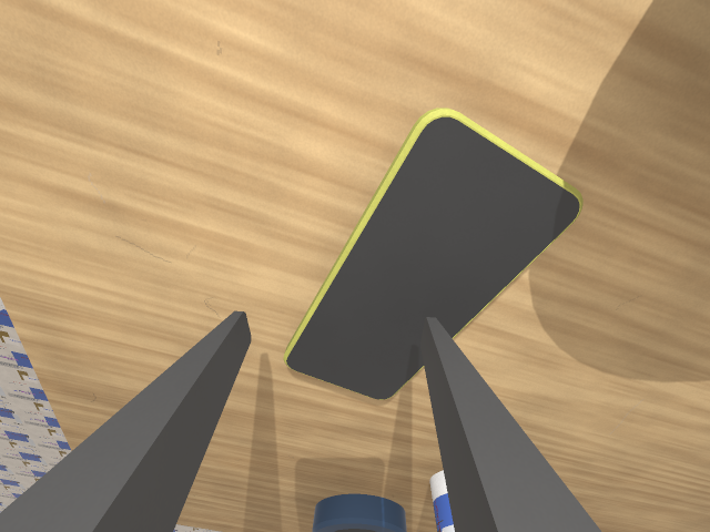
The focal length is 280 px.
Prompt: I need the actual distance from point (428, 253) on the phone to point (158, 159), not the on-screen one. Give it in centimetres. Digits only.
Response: 10.7

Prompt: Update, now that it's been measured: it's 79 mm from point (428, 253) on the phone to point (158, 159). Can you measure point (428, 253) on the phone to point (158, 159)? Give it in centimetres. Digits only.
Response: 7.9

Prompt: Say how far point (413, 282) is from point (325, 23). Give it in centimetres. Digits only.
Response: 6.7

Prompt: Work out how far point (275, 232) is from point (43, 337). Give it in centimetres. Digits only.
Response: 11.8

